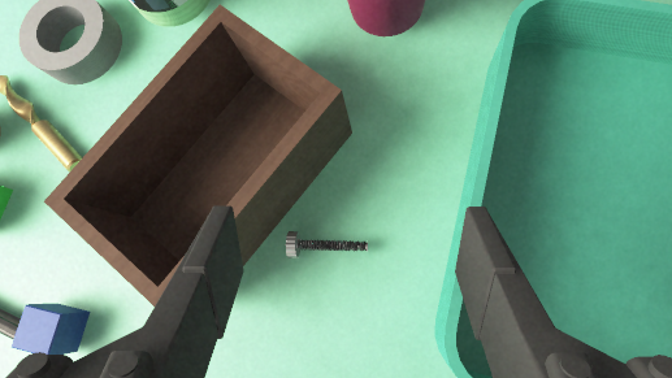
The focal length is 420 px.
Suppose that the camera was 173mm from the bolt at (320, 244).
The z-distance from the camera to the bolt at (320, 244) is 173mm.
